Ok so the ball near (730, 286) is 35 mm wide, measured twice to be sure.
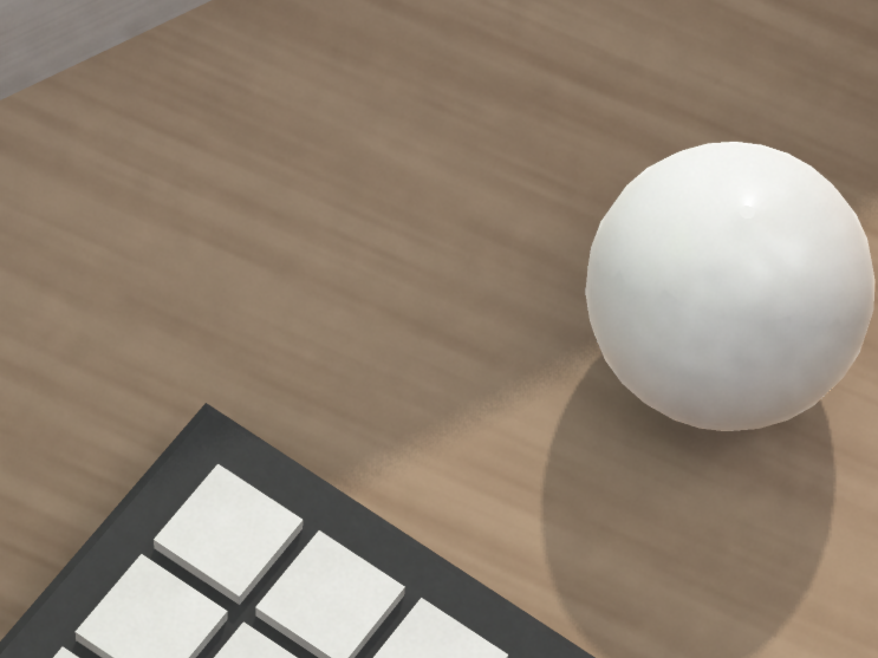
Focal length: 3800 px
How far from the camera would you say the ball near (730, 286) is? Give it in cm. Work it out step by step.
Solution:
True span = 3.5 cm (given)
Edges: (593, 240), (865, 331)
Apparent span = √((865 − 593)² + (331 − 240)²) = 287 px
Depth = focal length × true span ÷ apparent span = 3800 × 3.5 ÷ 287 = 46.3 cm
